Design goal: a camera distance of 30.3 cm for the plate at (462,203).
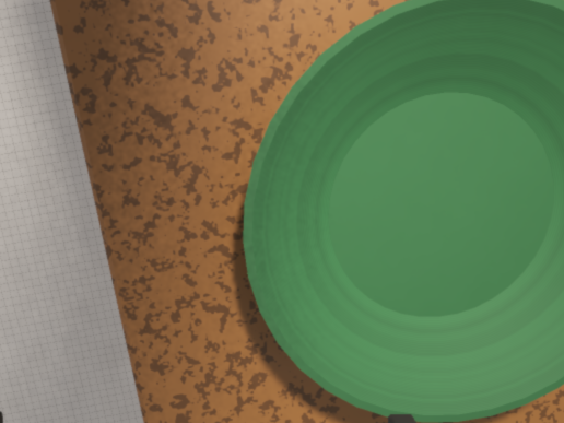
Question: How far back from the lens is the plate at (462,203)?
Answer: 24.1 cm from the camera.

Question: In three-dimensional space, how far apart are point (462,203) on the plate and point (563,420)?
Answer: I'd say 11.2 cm.

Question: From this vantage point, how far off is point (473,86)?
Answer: I'd say 23 cm.

